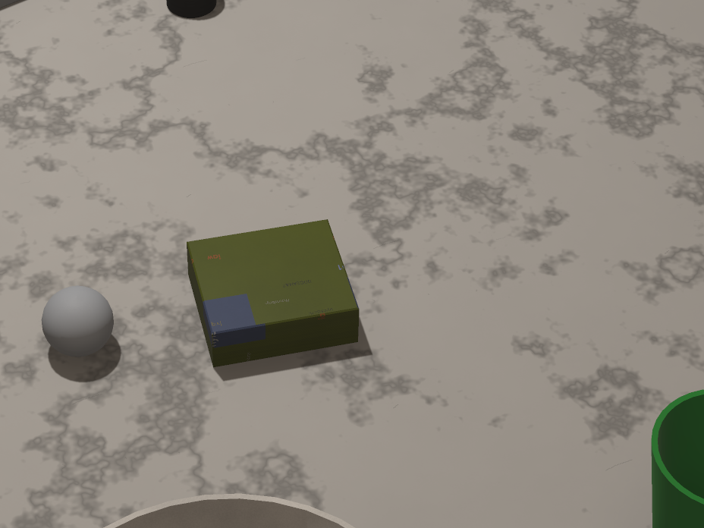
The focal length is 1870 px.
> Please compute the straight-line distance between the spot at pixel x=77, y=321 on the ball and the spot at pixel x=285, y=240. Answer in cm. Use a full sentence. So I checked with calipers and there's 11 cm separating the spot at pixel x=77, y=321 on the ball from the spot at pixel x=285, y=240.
From the spot at pixel x=77, y=321 on the ball to the spot at pixel x=285, y=240 it is 11 cm.
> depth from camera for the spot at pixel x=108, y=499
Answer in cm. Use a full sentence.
The distance between the lens and the spot at pixel x=108, y=499 is 82 cm.
